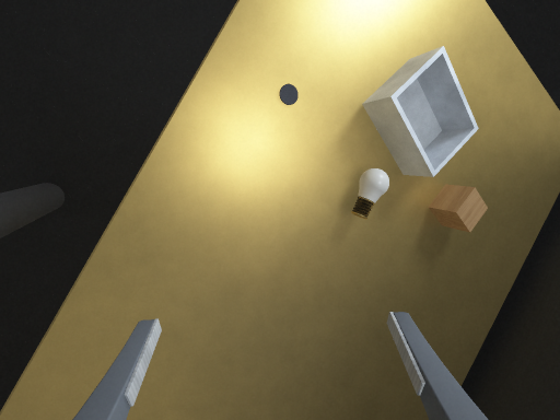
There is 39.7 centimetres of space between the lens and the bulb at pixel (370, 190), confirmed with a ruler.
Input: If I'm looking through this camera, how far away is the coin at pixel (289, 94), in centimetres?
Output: 36.3 centimetres.
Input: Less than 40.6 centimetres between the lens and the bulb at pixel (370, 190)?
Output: Yep
